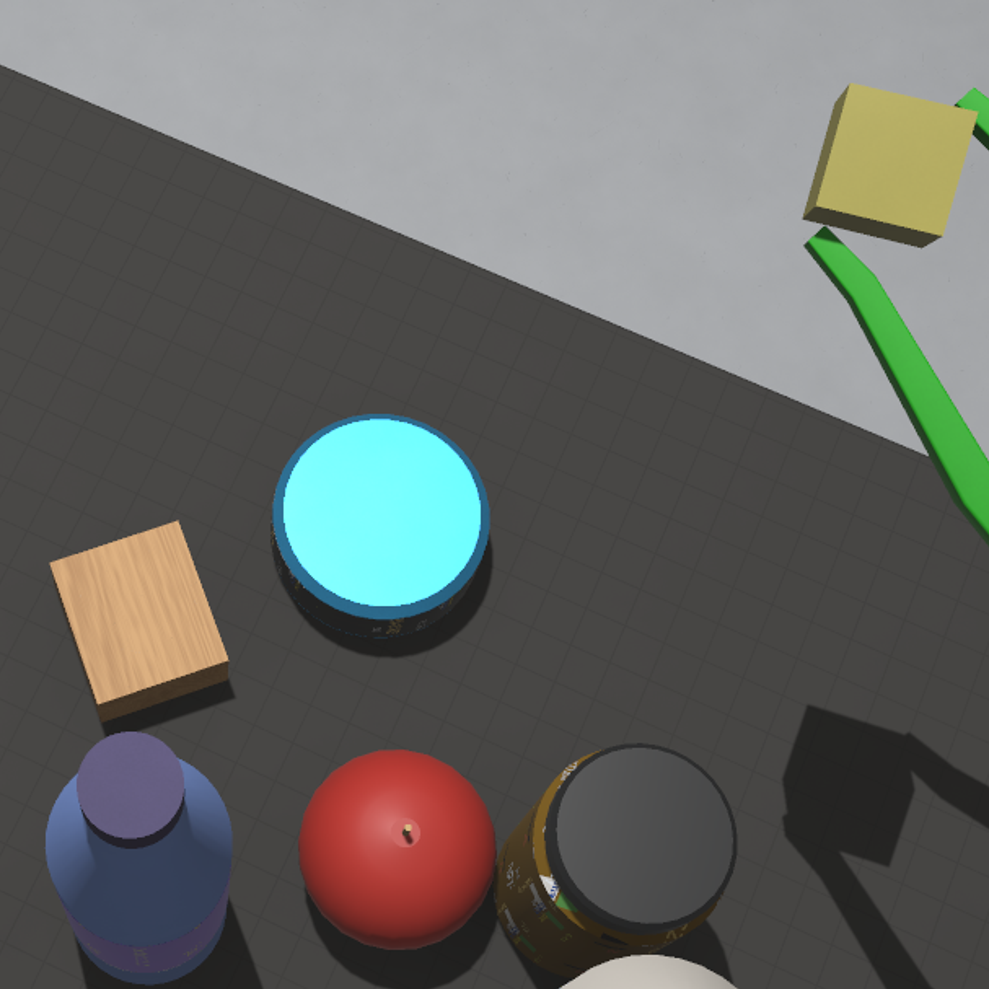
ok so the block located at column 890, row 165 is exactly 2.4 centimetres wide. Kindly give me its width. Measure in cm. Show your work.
Actual size ≈ 2.4 cm (given)
There's nothing to calculate: the width is 2.4 cm.
